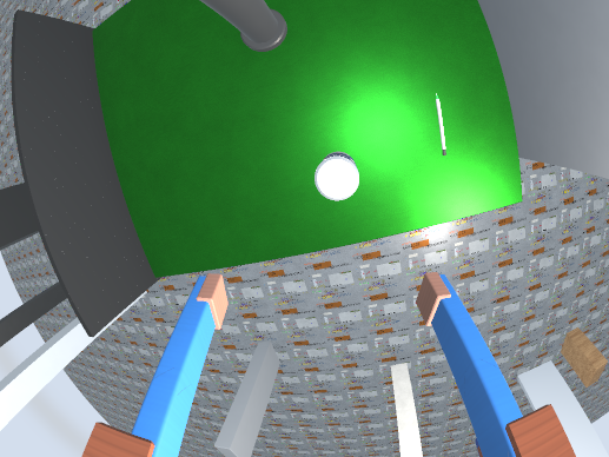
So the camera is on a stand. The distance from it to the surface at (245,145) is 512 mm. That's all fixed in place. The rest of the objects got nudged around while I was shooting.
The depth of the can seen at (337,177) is 388 mm.
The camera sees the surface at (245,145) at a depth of 512 mm.
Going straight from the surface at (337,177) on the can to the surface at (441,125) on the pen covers 242 mm.
